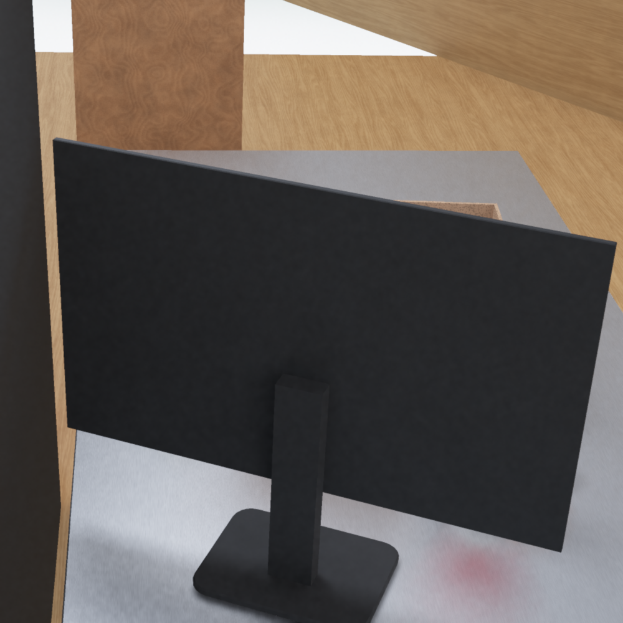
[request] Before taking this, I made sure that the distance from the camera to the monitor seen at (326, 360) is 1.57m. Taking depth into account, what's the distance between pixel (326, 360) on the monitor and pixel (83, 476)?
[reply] about 0.51m
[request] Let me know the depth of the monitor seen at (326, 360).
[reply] 1.57m
